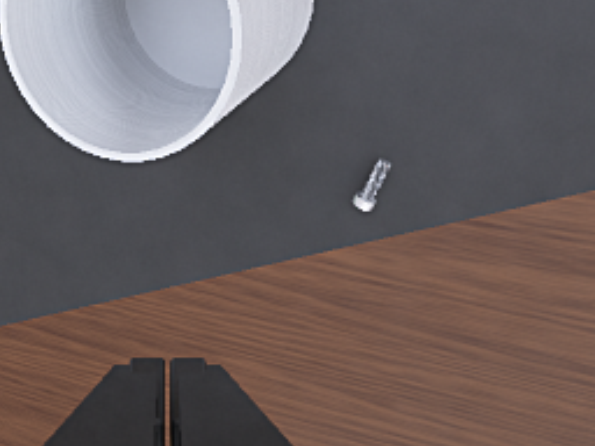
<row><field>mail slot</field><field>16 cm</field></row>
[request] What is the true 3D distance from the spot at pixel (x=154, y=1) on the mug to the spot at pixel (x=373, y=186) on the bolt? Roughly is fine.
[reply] ~13 cm.
